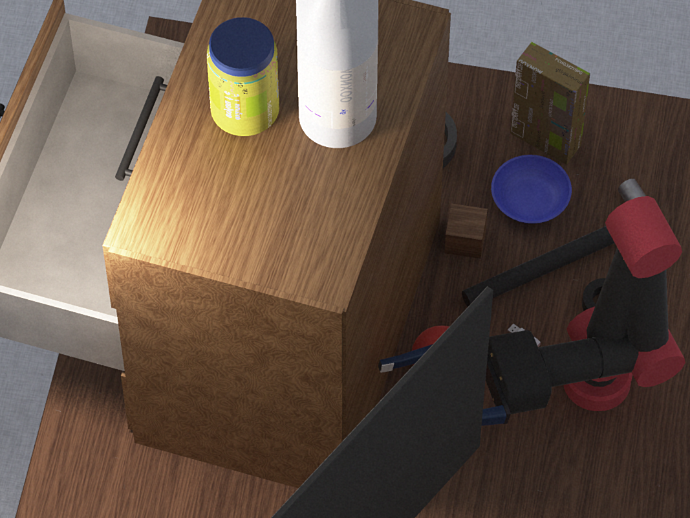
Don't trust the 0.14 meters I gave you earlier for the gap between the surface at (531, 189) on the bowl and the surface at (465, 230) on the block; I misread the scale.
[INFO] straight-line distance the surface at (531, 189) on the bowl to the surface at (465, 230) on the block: 0.13 meters
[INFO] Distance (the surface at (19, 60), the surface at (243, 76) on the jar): 1.58 meters
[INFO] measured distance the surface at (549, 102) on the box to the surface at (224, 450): 0.62 meters
